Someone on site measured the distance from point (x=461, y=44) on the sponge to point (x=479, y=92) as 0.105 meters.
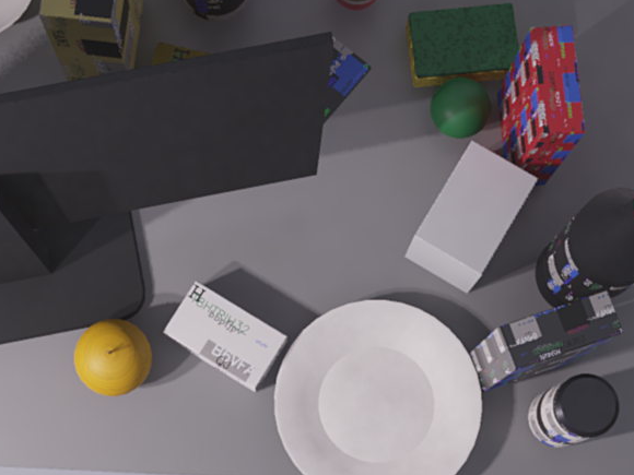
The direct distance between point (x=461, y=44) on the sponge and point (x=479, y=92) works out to 0.105 meters.
